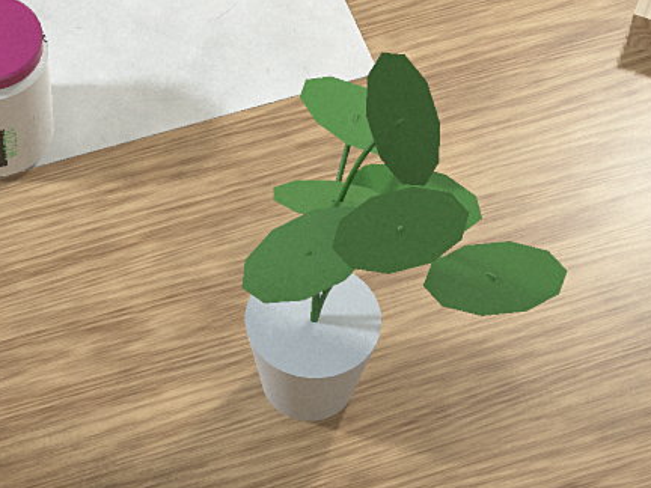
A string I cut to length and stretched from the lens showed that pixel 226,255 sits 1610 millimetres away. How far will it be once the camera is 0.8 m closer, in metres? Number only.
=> 0.81
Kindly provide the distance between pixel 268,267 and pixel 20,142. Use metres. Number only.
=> 0.29
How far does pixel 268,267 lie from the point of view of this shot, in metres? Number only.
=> 1.37
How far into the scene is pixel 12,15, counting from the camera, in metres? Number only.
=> 1.58
